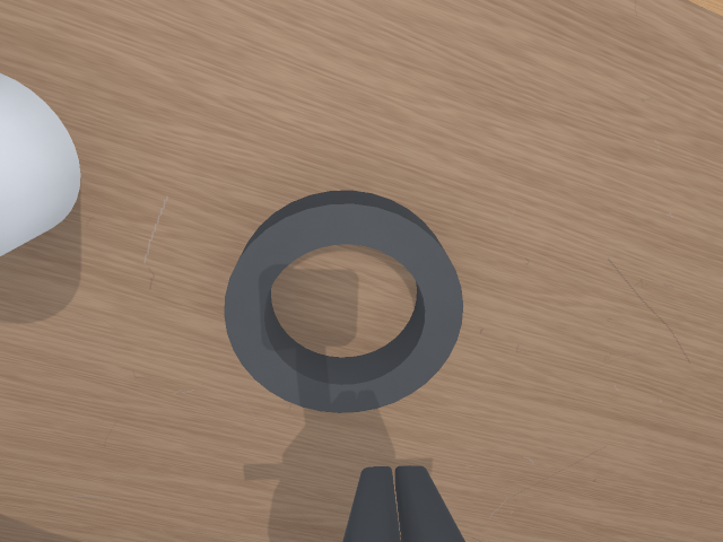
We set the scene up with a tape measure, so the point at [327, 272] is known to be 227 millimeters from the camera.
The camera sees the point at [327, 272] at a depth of 227 millimeters.
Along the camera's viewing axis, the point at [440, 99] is 196 millimeters out.
